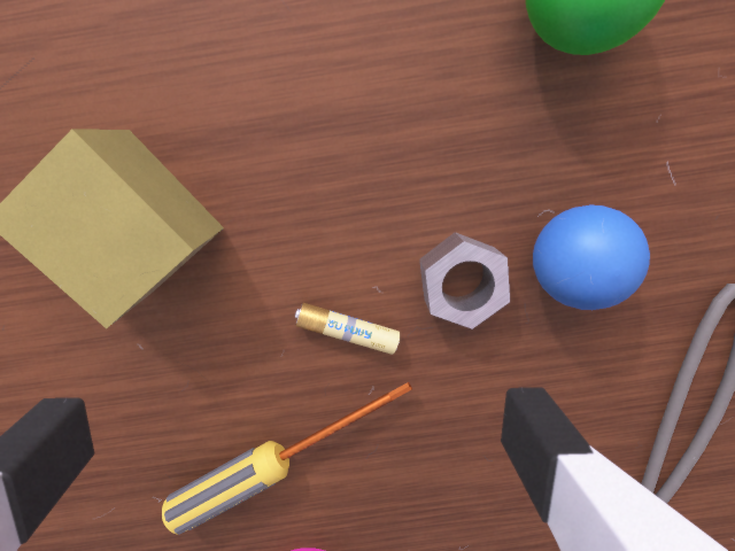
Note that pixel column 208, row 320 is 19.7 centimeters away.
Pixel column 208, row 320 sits 19.7 centimeters from the camera.
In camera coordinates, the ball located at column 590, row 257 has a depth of 15.4 centimeters.
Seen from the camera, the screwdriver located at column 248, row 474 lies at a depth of 20 centimeters.
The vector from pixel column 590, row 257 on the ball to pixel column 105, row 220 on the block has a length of 16.2 centimeters.
